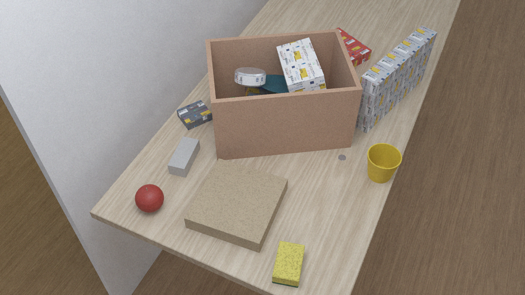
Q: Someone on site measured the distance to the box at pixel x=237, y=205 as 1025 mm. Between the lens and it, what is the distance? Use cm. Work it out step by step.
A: Depth ≈ 102.5 cm (your figure)
There's nothing to calculate: the depth is 102.5 cm.
